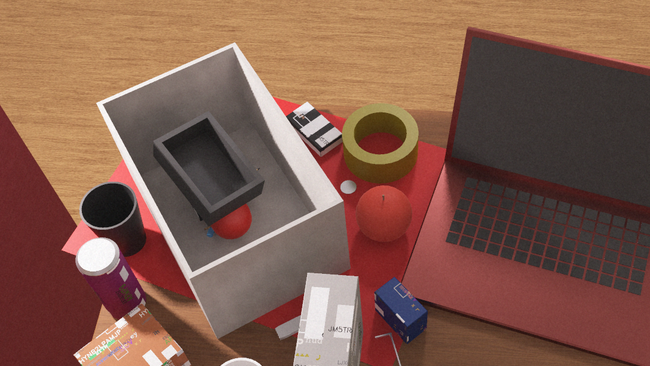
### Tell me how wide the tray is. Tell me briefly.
About 13.3 cm across.

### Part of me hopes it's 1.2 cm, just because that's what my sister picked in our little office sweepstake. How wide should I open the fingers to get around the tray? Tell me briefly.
Around 13.3 cm across.

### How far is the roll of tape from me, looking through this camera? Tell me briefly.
Its depth is about 123.1 cm.

